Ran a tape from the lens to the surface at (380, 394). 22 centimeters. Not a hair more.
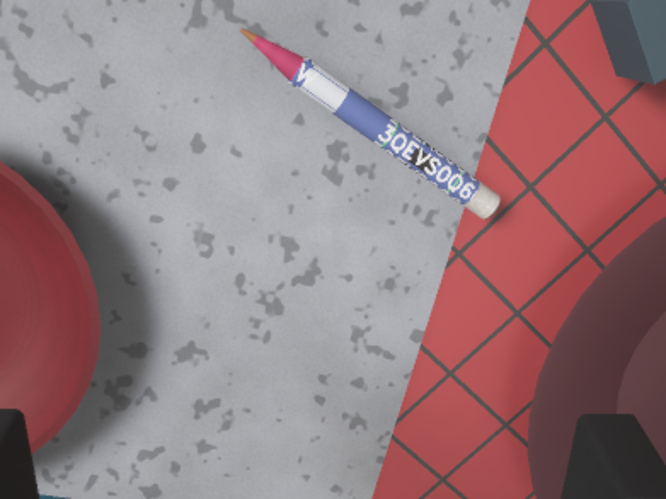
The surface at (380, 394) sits 22 centimeters from the camera.
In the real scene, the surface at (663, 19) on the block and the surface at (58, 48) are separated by 14 centimeters, point to point.
